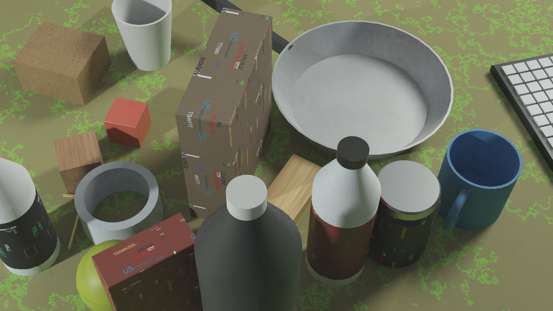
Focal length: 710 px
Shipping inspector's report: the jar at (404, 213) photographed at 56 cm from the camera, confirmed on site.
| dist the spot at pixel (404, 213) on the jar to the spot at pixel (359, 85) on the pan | 23 cm |
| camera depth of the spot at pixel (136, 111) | 69 cm |
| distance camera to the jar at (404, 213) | 56 cm |
